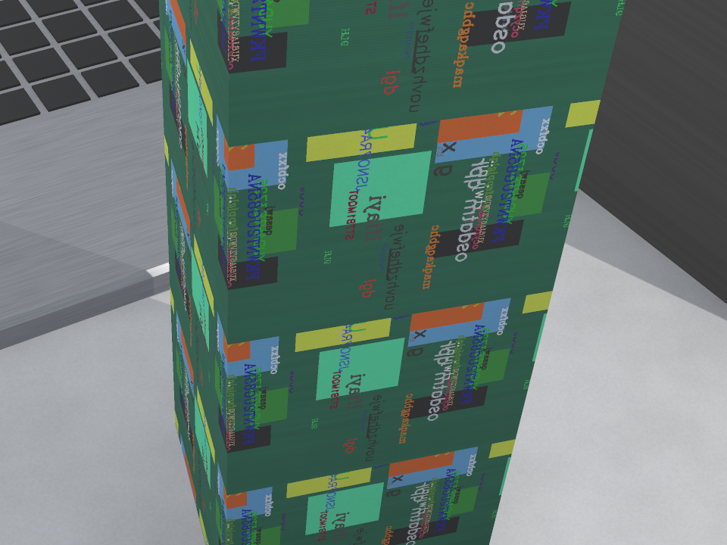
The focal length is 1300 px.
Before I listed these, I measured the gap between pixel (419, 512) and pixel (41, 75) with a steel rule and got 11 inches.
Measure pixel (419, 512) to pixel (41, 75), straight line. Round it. 11 inches
